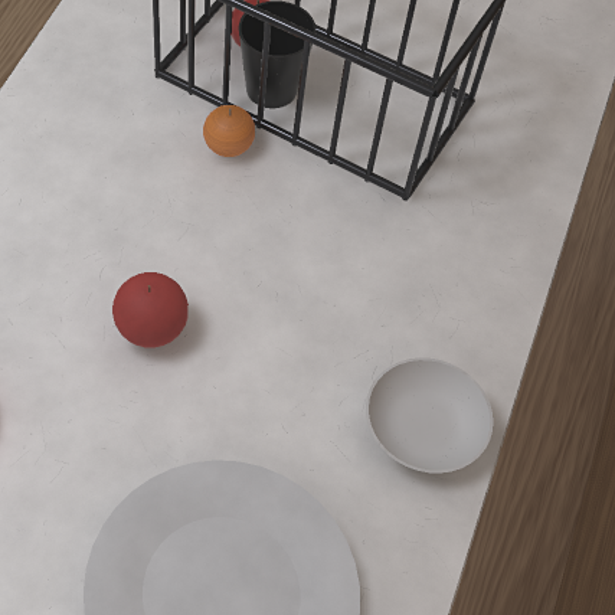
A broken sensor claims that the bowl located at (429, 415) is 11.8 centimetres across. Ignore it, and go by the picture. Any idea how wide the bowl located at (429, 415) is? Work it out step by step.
Distance from the camera ≈ 112.7 cm
Opposite edges: (384, 370), (473, 460)
Span in the image = √((473 − 384)² + (460 − 370)²) = 127 px
Focal length ≈ 1140 px
True span = distance from the camera × span in the image / focal length = 112.7 × 127 / 1140 = 12.6 cm
